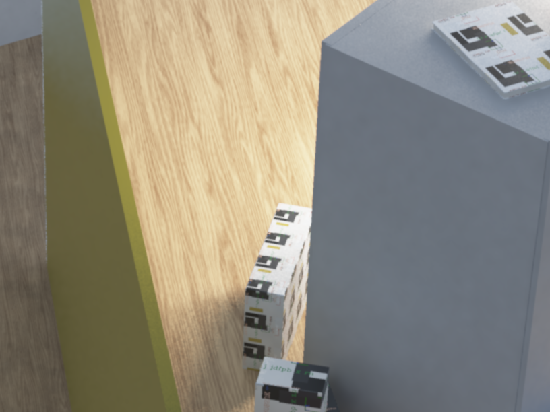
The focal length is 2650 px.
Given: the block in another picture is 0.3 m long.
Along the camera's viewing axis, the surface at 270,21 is 4.7 m out.
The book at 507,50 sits 3.5 m from the camera.
